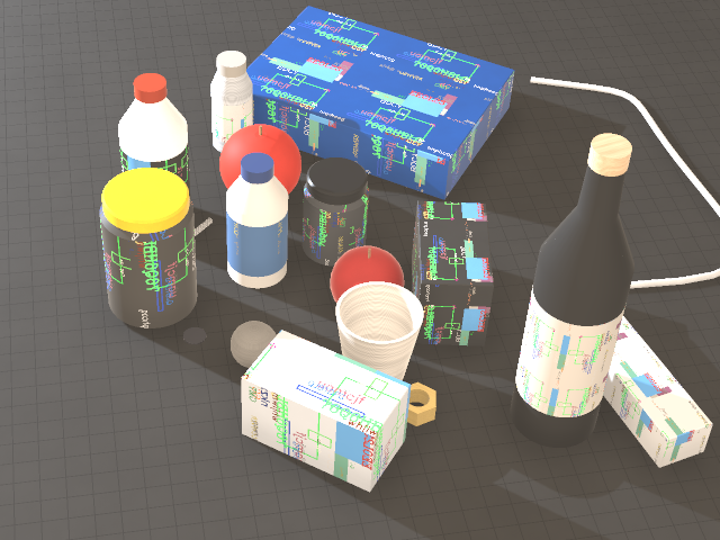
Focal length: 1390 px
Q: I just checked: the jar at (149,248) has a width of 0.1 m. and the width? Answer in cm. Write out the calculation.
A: Actual size = 10.0 cm (your figure)
There's nothing to calculate: the width is 10.0 cm.
